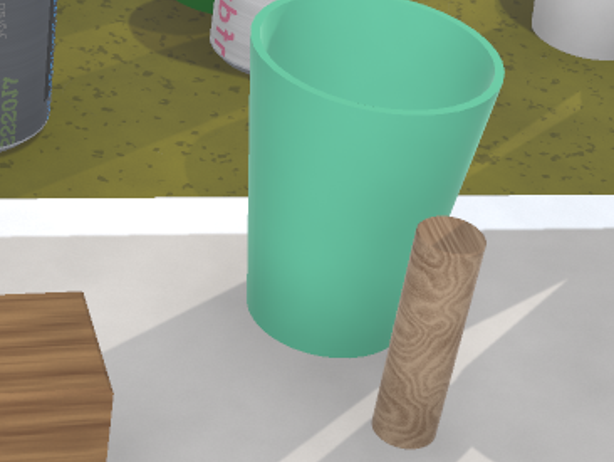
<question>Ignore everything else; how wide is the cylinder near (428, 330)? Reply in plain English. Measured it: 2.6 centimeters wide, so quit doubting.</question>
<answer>2.6 centimeters</answer>
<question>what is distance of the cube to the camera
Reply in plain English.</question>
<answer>It's 54.8 centimeters away.</answer>
